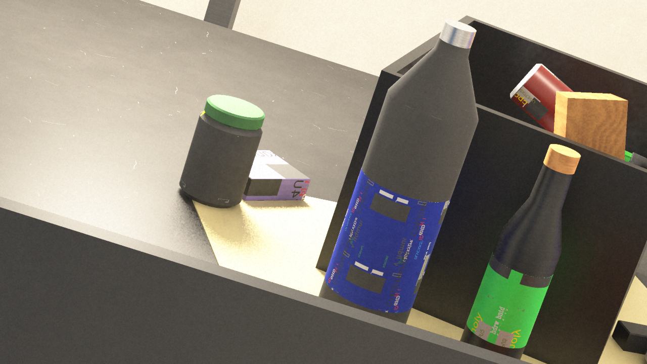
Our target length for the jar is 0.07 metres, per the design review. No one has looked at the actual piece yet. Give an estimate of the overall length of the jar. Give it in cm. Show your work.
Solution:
Distance from the camera ≈ 180.8 cm
Opposite edges: (206, 204), (238, 99)
Span in the image = √((238 − 206)² + (204 − 99)²) = 110 px
Focal length ≈ 1690 px
Actual span = distance from the camera × span in the image / focal length = 180.8 × 110 / 1690 = 11.8 cm
